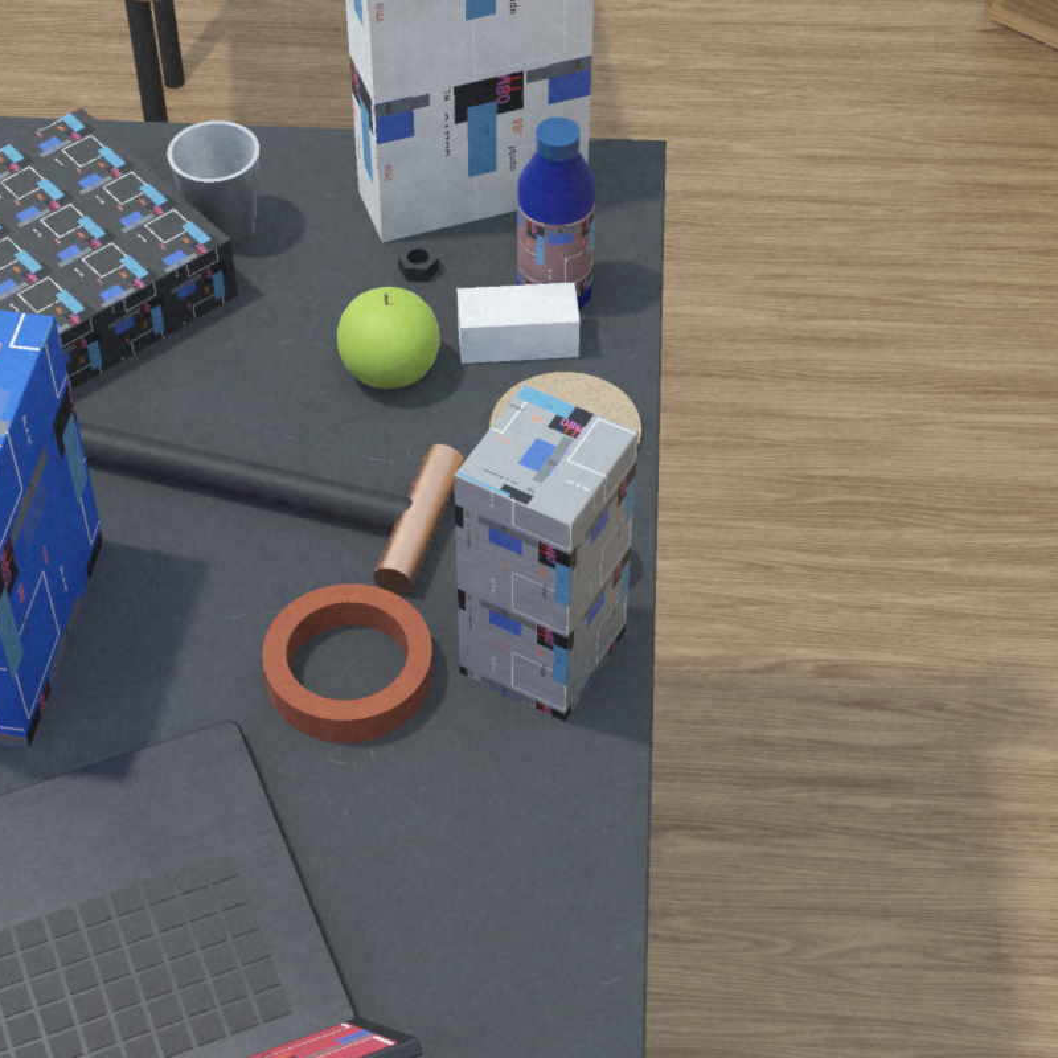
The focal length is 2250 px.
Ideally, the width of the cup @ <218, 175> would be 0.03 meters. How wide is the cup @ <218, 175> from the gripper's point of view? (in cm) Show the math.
Distance ~ 160.6 cm
Opposite edges: (177, 185), (257, 185)
Size in the image = 257 - 177 = 80 px
Physical size = distance * size in the image / focal length = 160.6 * 80 / 2250 = 5.7 cm
